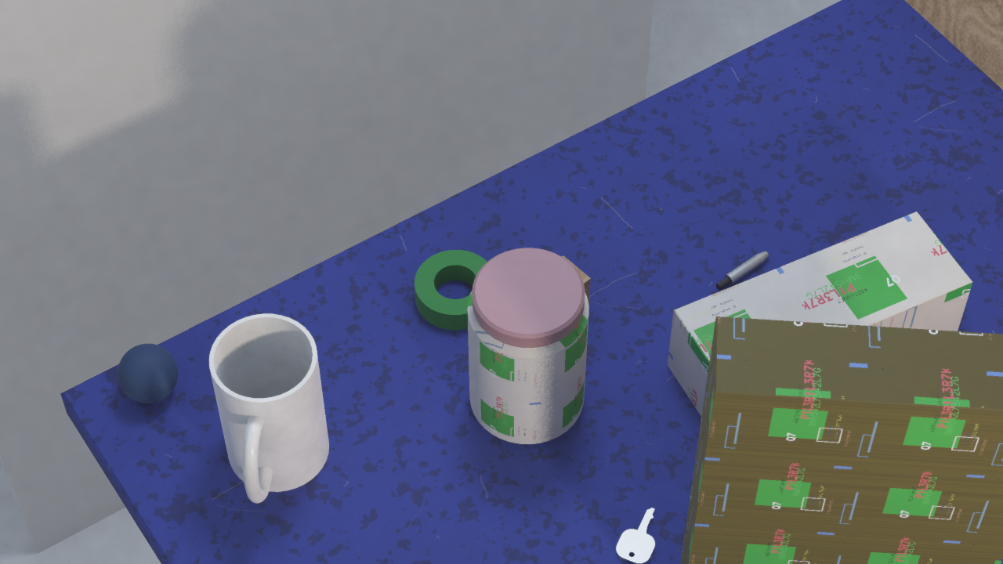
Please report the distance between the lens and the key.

about 4.4 feet

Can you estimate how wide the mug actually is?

about 0.2 feet

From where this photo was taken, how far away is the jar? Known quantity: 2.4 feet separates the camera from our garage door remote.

about 4.3 feet

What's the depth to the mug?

about 4.3 feet

